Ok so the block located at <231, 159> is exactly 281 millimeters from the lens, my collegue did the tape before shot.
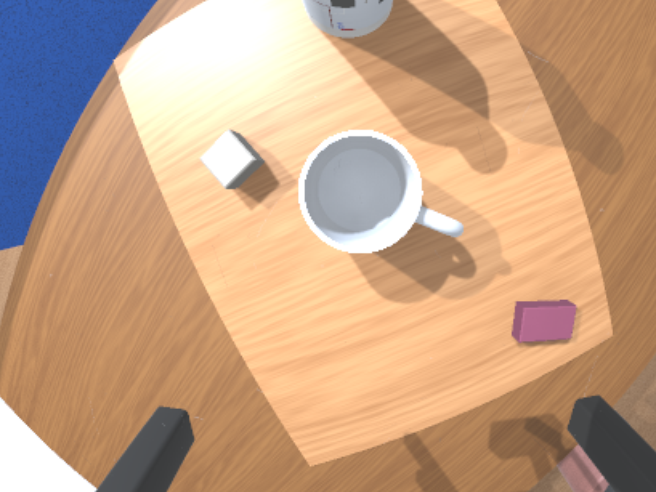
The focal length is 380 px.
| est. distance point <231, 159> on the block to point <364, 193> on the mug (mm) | 109 |
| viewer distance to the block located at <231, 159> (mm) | 281 |
